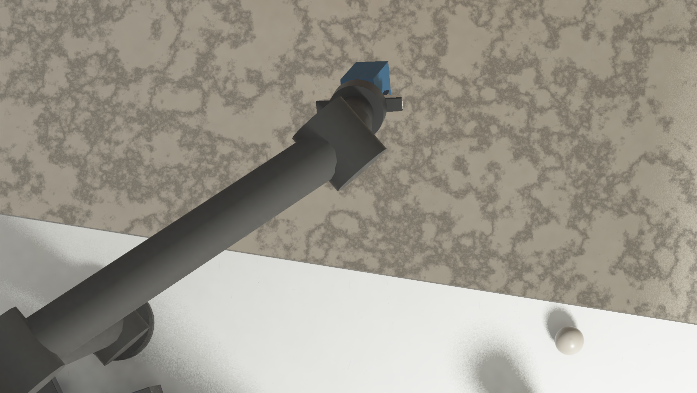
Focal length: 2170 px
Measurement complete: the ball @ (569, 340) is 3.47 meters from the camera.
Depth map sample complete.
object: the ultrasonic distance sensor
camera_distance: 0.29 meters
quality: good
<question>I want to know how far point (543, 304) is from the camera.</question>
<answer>3.52 meters</answer>
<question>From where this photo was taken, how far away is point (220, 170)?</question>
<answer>4.43 meters</answer>
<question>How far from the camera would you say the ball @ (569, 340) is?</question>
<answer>3.47 meters</answer>
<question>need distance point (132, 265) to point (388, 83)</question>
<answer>0.65 meters</answer>
